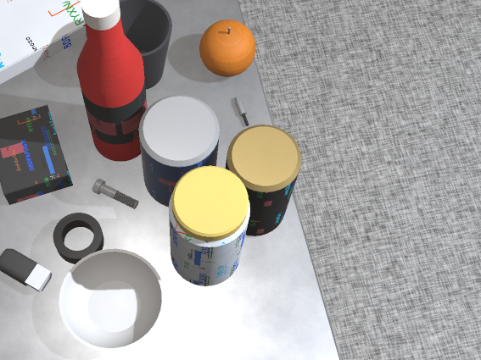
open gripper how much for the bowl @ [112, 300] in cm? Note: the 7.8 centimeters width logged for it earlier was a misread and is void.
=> 9.9 centimeters.
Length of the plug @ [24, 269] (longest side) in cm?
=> 5.4 centimeters.
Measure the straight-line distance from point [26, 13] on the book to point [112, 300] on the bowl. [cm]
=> 33.7 centimeters.
